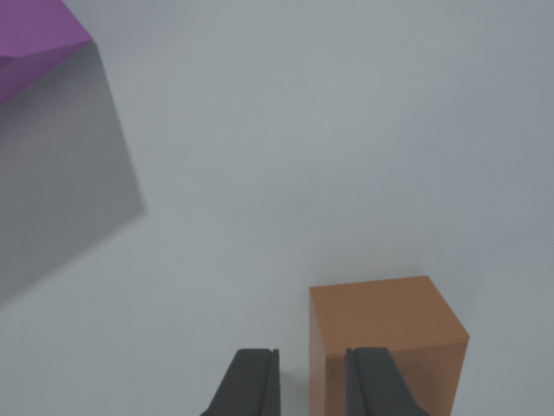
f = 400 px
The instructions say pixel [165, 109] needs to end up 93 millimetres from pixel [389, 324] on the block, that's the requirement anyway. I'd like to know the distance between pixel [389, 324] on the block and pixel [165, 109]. Roughly 89 millimetres.
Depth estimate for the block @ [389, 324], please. Roughly 119 millimetres.
